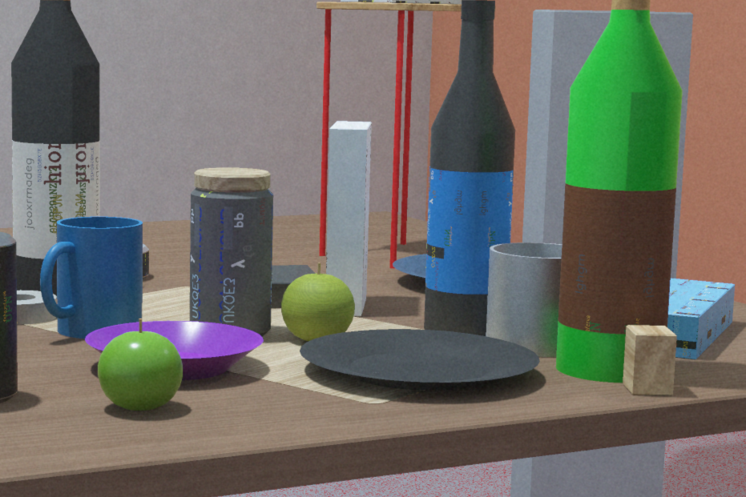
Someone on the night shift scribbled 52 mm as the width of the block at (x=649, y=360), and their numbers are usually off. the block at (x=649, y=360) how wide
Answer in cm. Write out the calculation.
Depth ≈ 119.5 cm
Endpoints: (624, 359), (675, 362)
Apparent span = √((675 − 624)² + (362 − 359)²) = 51 px
Focal length ≈ 1540 px
True span = depth × apparent span / focal length = 119.5 × 51 / 1540 = 4.0 cm
